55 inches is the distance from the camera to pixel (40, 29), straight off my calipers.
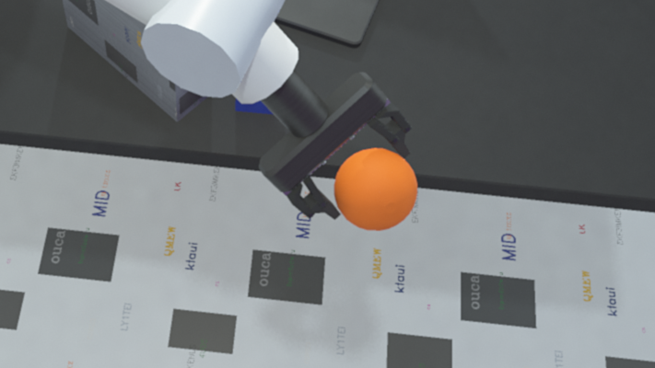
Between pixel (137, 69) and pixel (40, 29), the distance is 7 inches.
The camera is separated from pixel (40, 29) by 55 inches.
